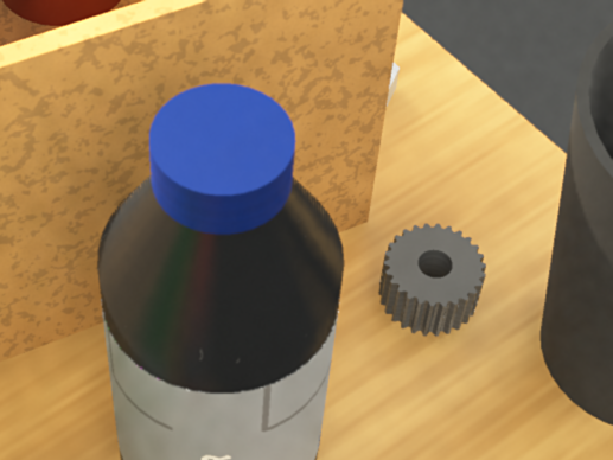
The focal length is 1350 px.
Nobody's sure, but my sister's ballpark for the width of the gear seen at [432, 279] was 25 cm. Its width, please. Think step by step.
Distance ≈ 40.5 cm
Opposite edges: (383, 267), (479, 291)
Size in the image = sqrt((479 - 383)^2 + (291 - 267)^2) = 99 px
Physical size = distance * size in the image / focal length = 40.5 * 99 / 1350 = 3.0 cm
